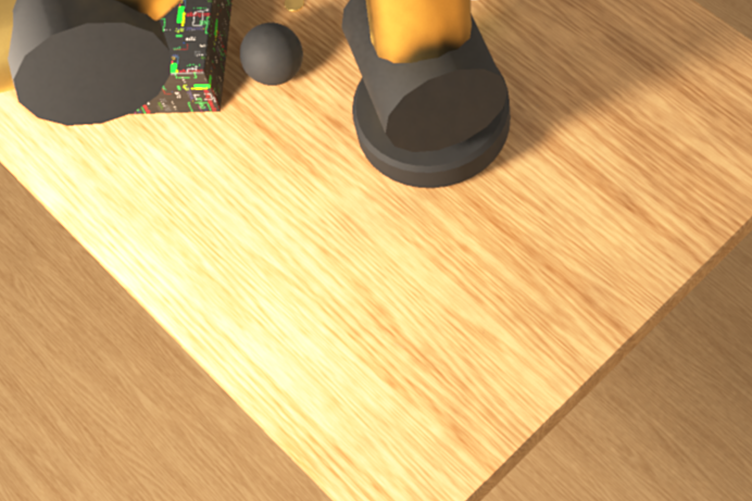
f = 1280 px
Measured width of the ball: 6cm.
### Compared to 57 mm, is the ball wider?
Yes.

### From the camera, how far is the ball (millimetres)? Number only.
1240

